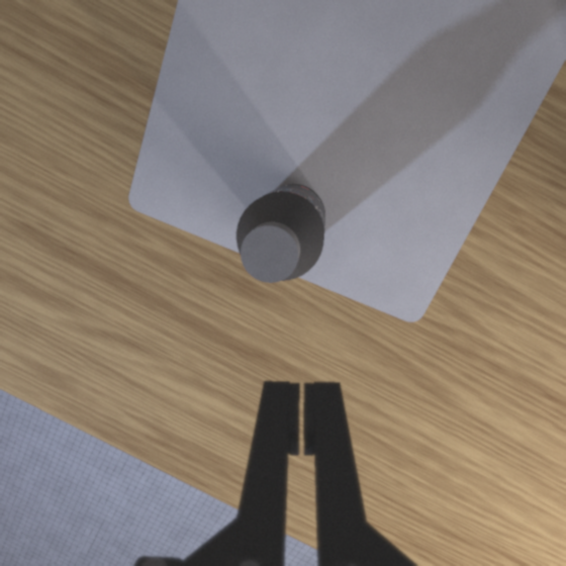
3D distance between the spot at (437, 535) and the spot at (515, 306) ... 10.5 inches
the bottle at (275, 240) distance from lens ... 7.9 inches
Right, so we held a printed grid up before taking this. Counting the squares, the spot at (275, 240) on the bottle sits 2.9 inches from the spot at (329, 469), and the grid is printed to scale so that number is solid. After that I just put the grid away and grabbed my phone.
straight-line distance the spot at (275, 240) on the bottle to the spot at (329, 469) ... 2.9 inches
